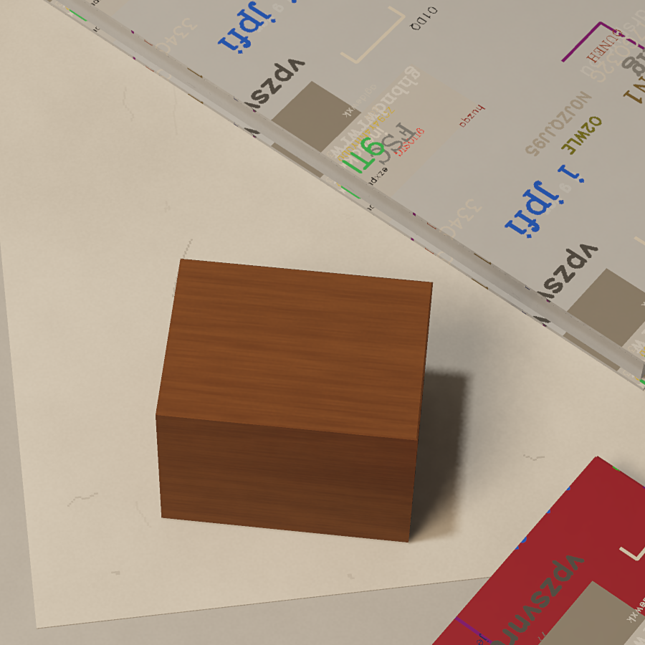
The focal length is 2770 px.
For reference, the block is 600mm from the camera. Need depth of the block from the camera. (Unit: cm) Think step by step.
Distance from the camera ≈ 60.0 cm (as stated)
No estimate is needed, so the answer is 60.0 cm.
